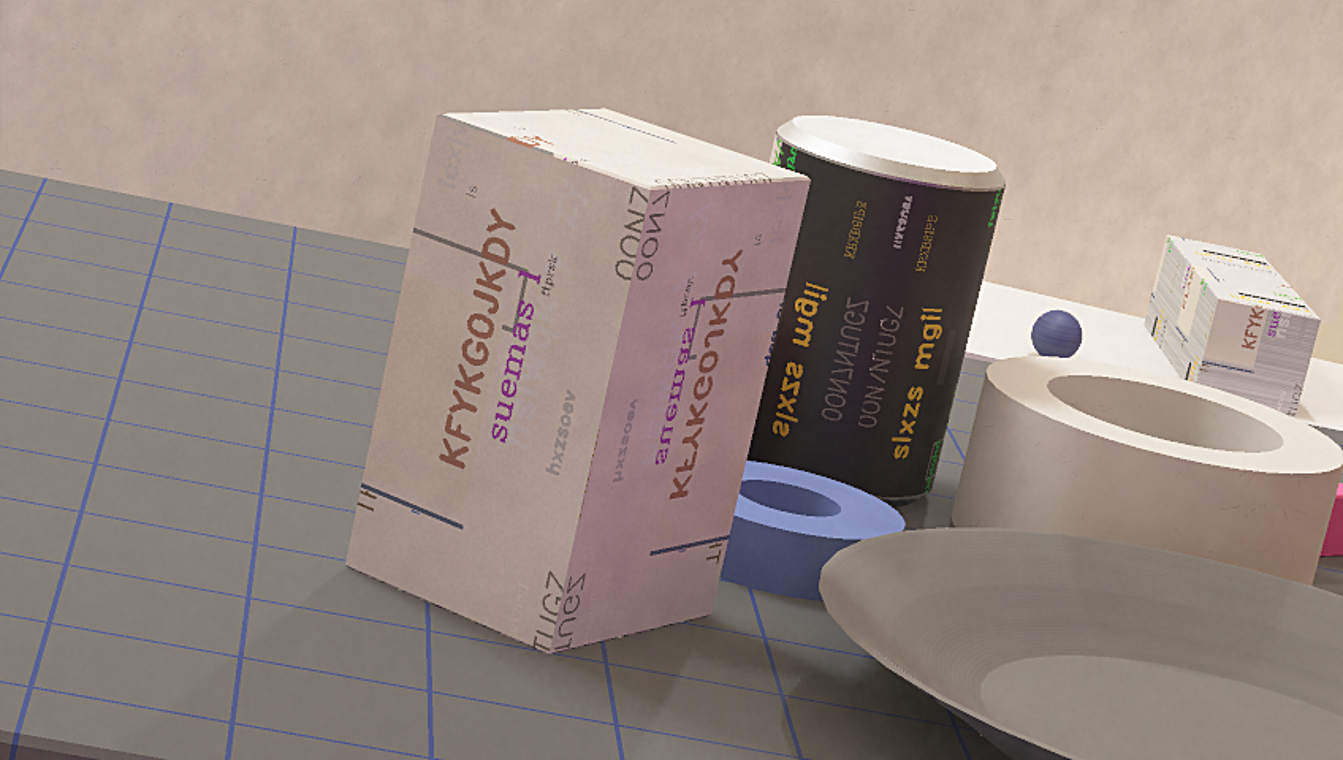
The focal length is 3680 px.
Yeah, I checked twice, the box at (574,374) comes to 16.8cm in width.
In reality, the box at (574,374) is 16.8cm wide.
